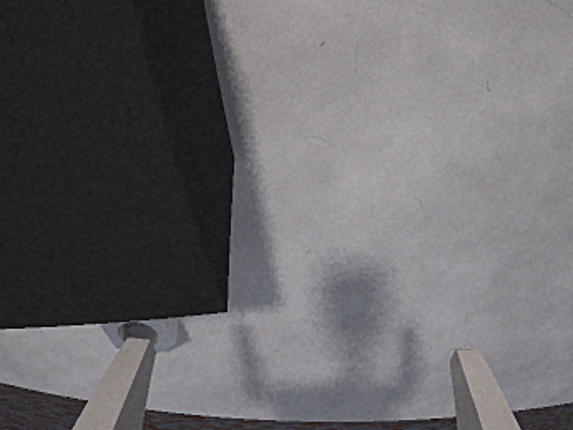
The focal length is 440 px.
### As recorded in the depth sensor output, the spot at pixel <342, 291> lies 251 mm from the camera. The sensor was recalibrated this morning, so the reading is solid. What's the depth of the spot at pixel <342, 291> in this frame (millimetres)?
Based on your figure, 251 mm.

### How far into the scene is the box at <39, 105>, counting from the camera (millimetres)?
80 mm.

